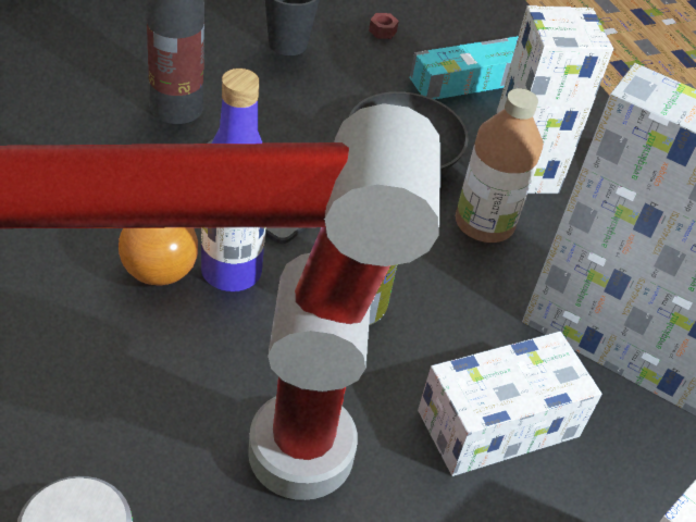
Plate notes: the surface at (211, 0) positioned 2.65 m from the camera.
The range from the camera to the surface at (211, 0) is 2.65 m.
